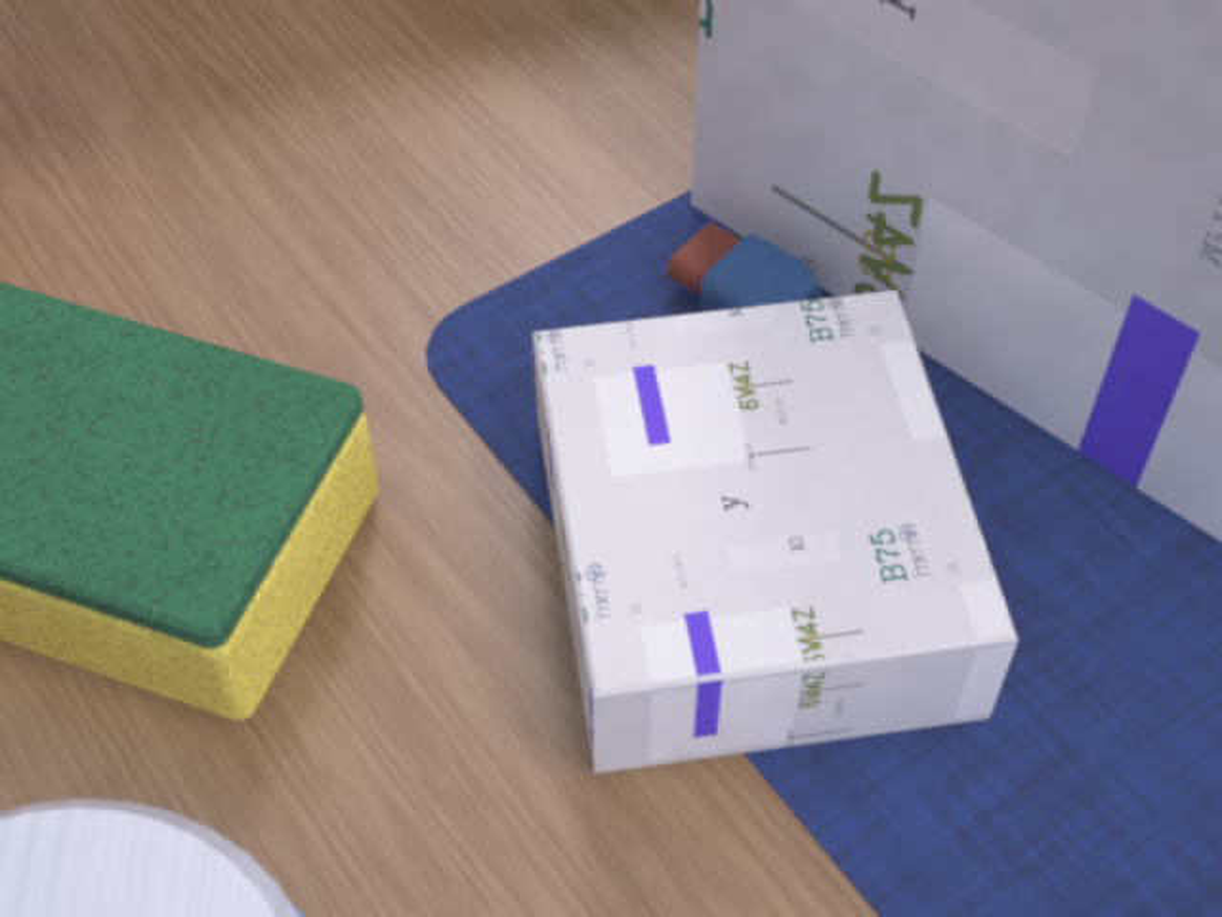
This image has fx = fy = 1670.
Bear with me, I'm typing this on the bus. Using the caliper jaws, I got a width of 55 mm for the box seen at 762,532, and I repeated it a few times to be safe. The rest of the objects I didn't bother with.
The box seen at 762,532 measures 55 mm across.
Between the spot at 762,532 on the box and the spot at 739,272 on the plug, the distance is 60 mm.
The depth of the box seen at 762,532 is 221 mm.
